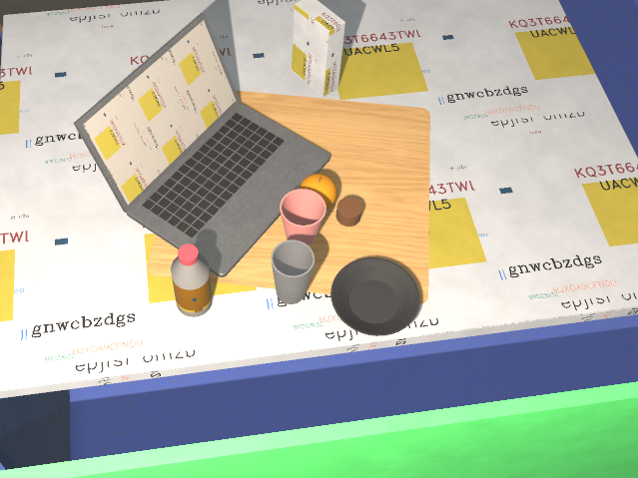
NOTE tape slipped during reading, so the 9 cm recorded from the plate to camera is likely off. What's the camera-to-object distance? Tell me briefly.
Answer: Maybe 135 cm.
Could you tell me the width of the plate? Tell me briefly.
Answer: Roughly 14 cm.
